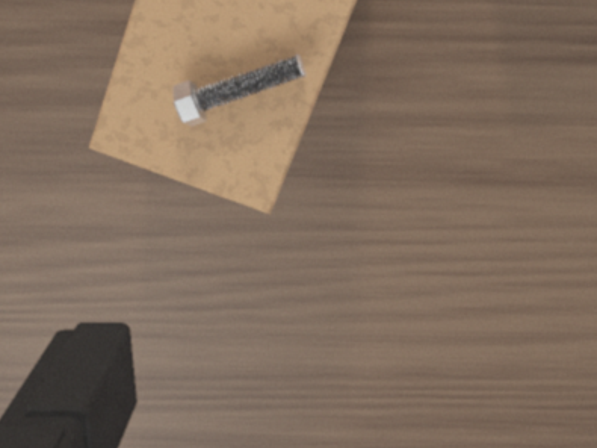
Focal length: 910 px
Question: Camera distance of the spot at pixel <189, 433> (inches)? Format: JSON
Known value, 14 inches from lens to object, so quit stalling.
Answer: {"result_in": 14}

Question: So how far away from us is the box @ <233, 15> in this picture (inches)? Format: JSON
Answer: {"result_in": 8.4}

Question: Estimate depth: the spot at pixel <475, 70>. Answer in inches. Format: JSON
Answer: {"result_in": 11.5}

